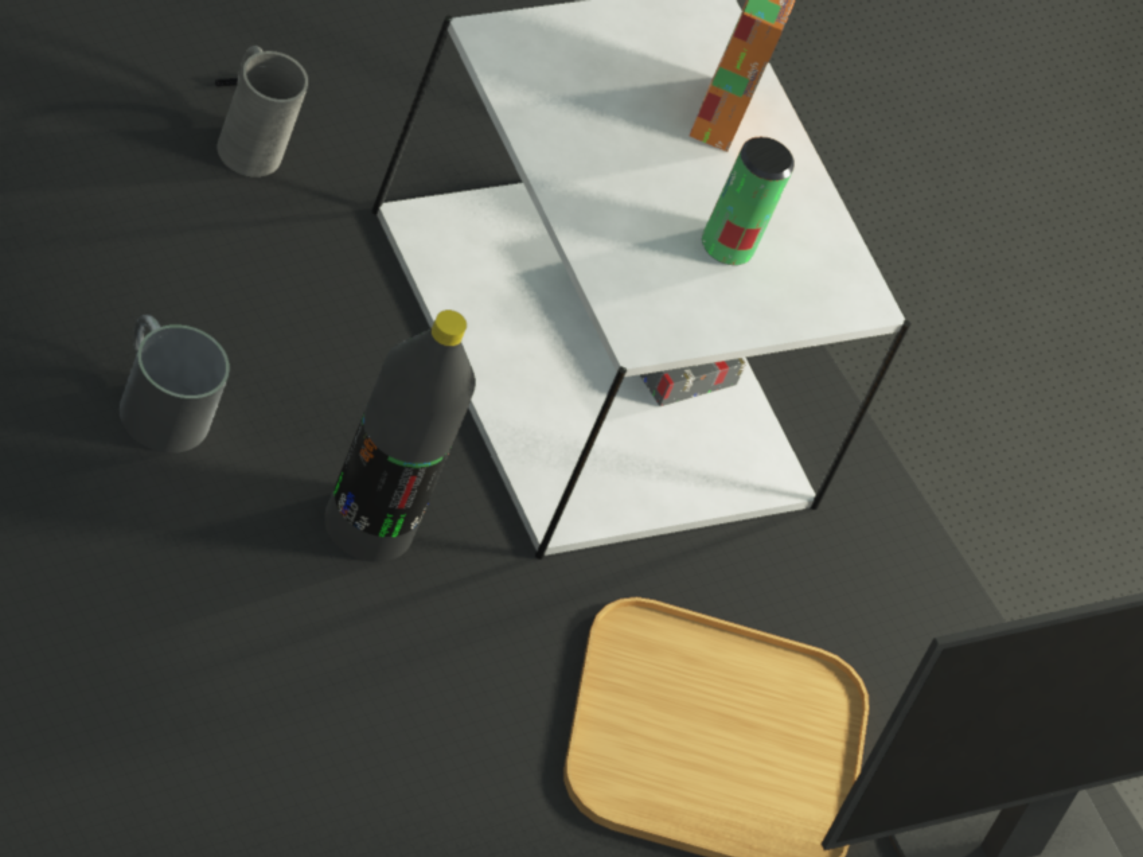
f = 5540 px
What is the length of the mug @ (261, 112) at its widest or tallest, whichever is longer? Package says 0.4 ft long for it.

0.4 ft

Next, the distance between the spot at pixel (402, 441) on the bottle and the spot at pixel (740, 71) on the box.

1.5 ft

